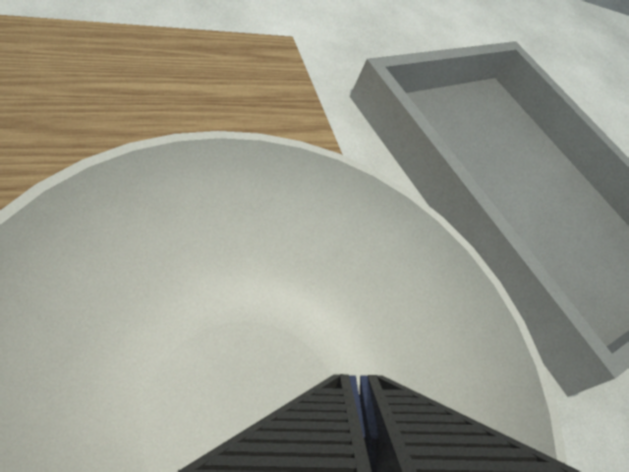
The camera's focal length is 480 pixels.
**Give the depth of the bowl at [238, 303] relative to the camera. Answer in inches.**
Approx. 6.7 in.

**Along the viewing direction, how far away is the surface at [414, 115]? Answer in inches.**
Approx. 8.9 in.

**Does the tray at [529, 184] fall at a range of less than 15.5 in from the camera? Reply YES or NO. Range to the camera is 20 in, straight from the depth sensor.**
NO.

